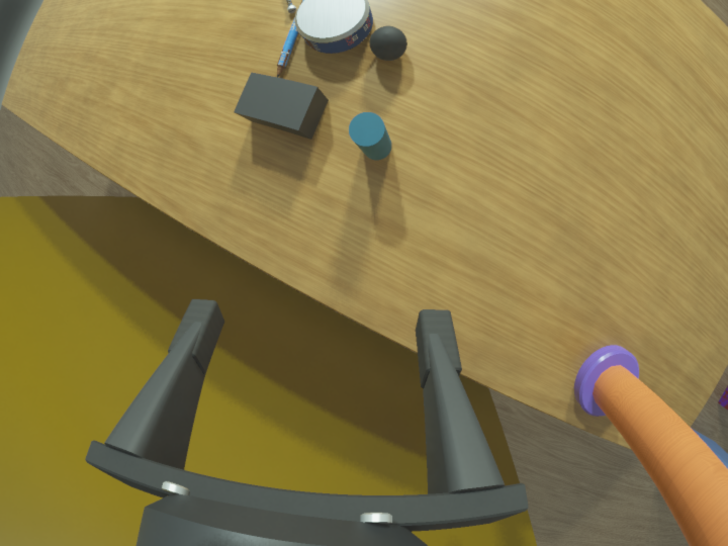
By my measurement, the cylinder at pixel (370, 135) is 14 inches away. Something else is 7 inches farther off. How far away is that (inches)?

It works out to 21 inches.

